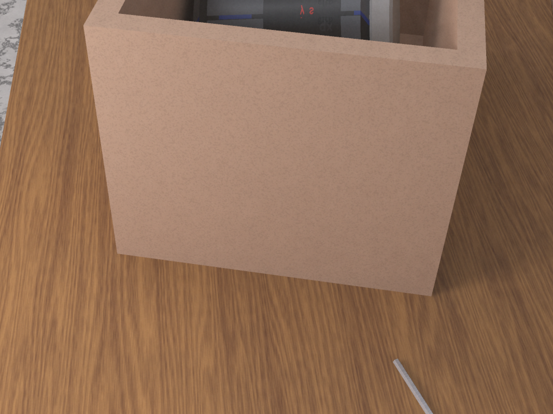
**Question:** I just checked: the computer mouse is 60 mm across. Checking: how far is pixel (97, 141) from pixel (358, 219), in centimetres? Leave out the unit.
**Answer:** 22.9

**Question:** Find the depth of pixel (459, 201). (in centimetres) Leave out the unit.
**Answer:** 59.3

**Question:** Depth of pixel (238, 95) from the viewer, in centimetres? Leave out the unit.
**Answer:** 44.7

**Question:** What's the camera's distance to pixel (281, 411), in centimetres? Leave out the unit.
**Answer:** 47

